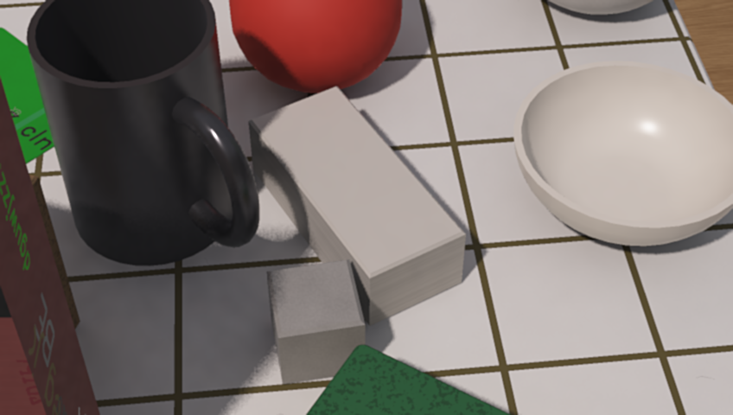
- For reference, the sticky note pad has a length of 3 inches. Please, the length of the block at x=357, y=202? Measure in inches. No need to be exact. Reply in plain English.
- I make the block at x=357, y=202 about 4 inches.
